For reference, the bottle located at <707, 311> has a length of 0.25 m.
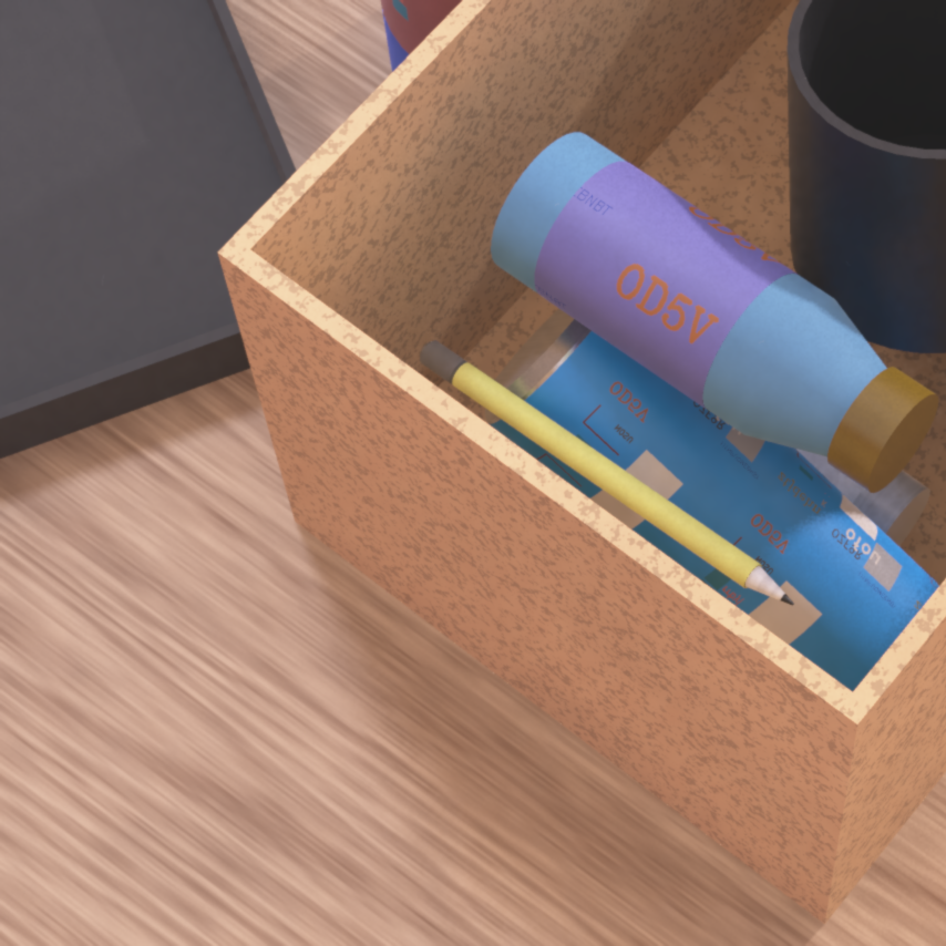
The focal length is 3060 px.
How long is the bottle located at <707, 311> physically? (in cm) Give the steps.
Actual span ≈ 25.0 cm (from the question)
So the length is 25.0 cm.
